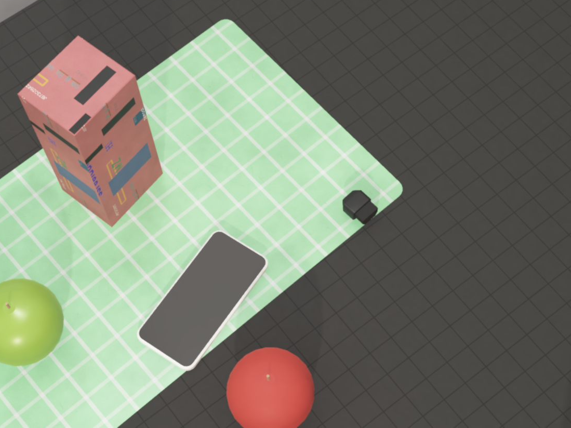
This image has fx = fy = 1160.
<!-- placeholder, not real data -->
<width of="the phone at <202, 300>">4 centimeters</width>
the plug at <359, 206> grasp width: 3 centimeters.
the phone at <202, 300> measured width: 7 centimeters.
